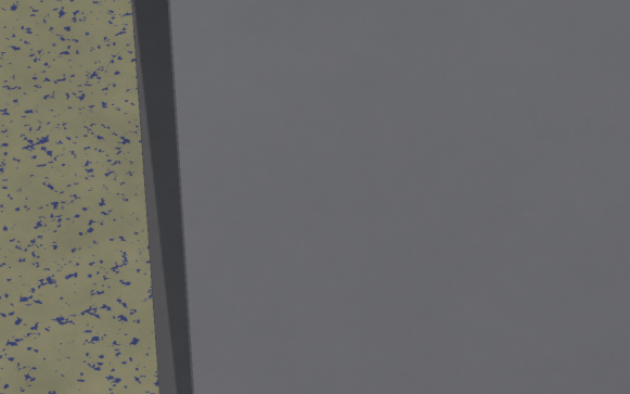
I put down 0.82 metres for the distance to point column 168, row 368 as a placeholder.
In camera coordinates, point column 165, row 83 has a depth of 1.176 metres.
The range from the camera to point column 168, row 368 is 1.338 metres.
